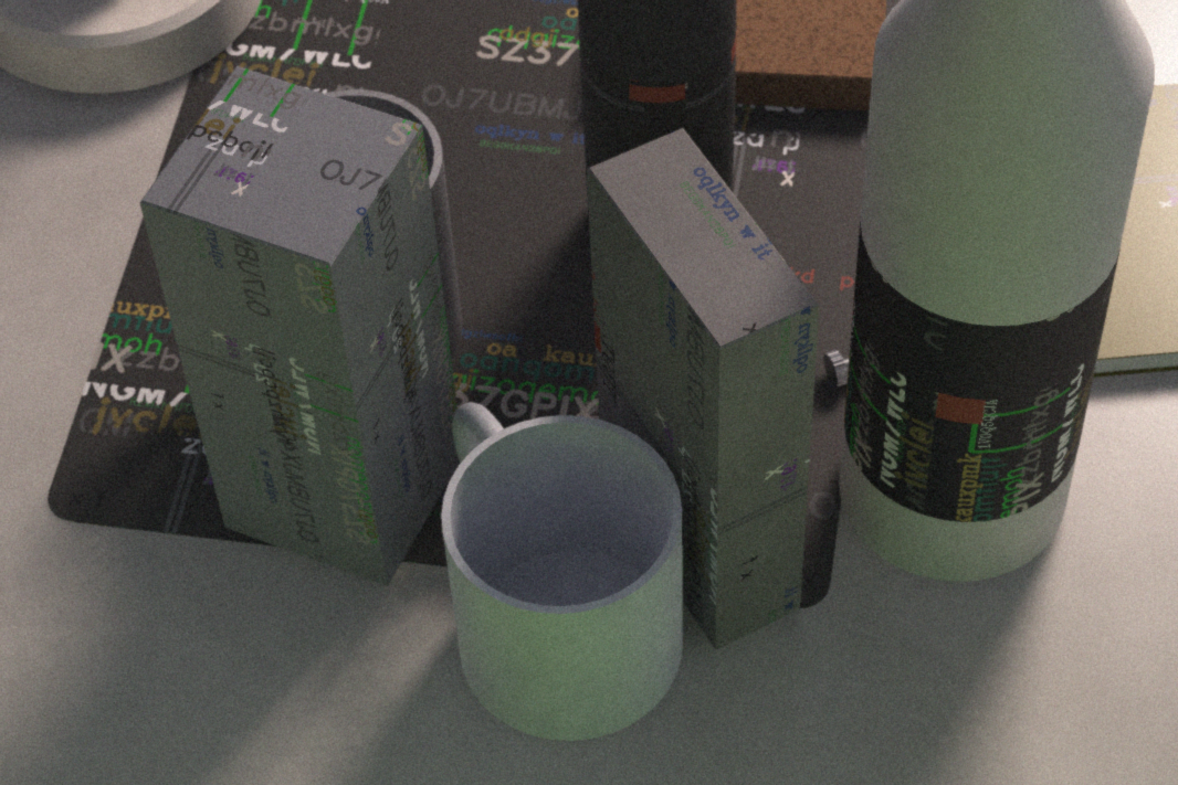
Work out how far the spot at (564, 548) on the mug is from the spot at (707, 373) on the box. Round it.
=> 0.17 m
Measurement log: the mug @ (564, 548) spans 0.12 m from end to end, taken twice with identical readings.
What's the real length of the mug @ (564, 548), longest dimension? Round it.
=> 0.12 m
